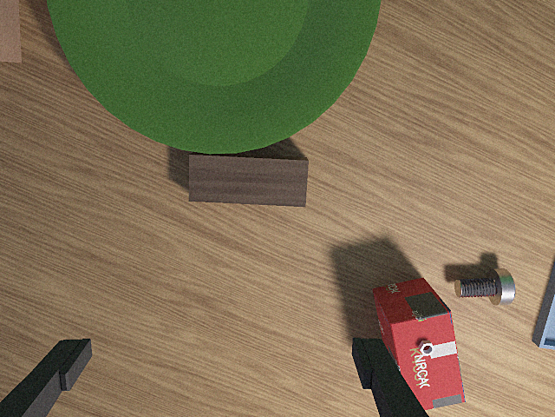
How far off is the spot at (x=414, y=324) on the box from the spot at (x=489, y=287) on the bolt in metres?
Around 0.088 m.
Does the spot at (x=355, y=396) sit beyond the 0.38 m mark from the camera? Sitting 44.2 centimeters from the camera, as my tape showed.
Yes.
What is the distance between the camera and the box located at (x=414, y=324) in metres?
Around 0.352 m.
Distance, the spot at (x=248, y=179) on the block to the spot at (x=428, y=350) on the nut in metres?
Around 0.187 m.
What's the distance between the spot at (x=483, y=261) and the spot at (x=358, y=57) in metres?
Around 0.205 m.
